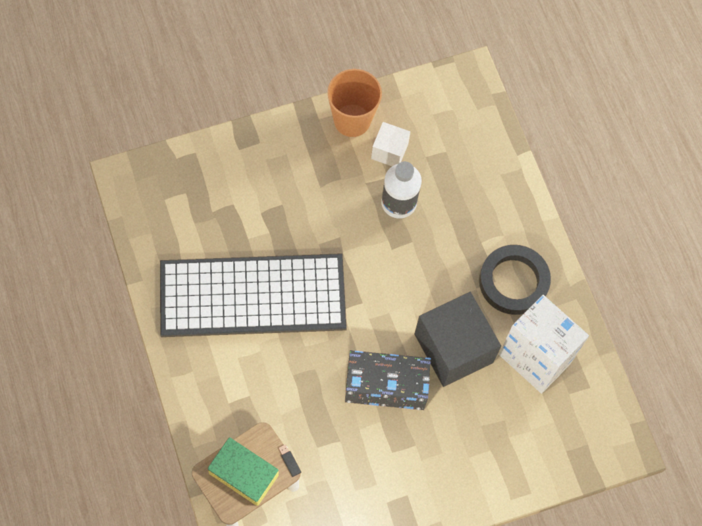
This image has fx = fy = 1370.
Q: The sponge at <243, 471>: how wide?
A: around 0.06 meters
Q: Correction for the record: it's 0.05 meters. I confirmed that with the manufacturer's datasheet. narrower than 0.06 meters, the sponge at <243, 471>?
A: yes
